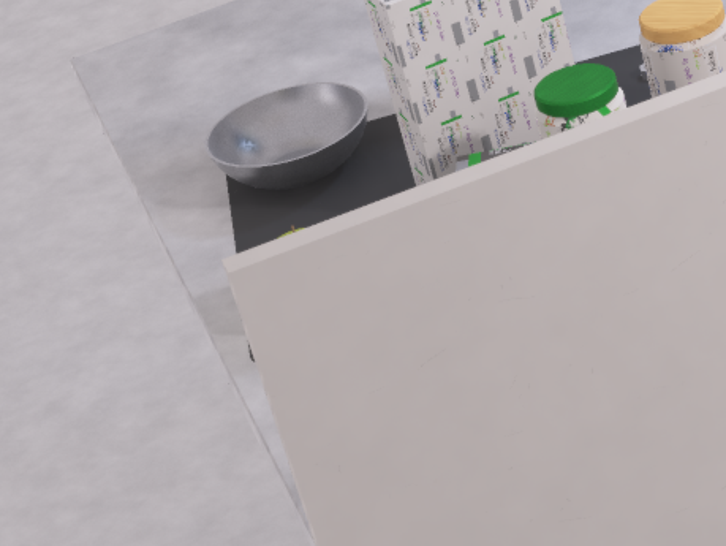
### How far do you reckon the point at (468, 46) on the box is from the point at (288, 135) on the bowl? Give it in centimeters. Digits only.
31

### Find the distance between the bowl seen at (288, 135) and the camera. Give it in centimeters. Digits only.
240

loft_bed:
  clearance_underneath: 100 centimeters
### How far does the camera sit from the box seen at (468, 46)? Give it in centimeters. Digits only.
215

